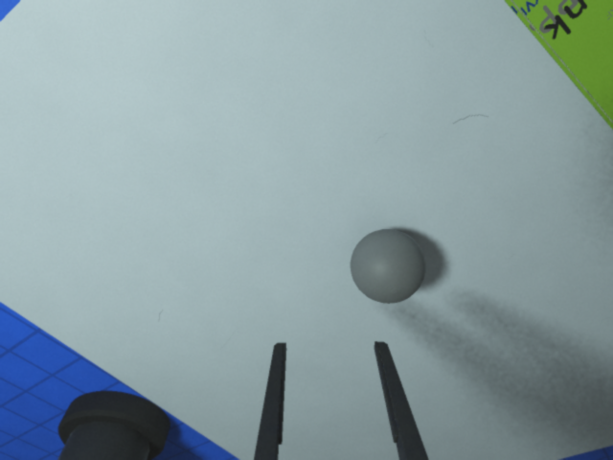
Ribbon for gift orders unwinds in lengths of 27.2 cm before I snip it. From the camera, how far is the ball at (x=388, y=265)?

about 19.8 cm

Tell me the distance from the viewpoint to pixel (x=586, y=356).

about 29.9 cm

